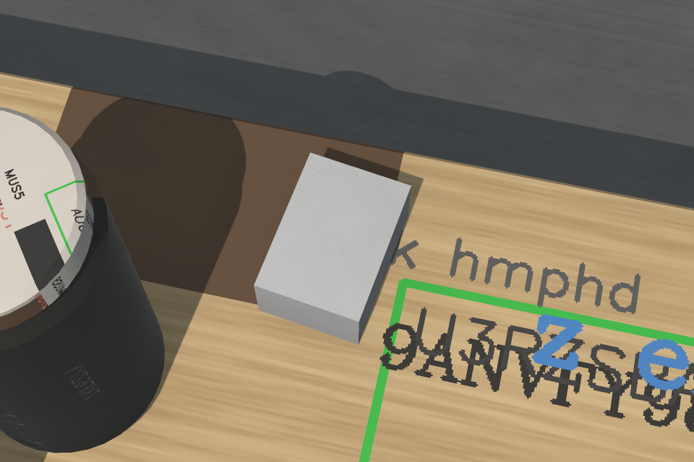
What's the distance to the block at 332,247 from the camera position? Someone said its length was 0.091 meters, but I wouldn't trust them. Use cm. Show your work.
True span ≈ 6.2 cm
Opposite edges: (302, 324), (361, 169)
Span in pixels = √((361 − 302)² + (324 − 169)²) = 166 px
Focal length ≈ 1240 px
Distance = focal length × true span / span in pixels = 1240 × 6.2 / 166 = 46.3 cm
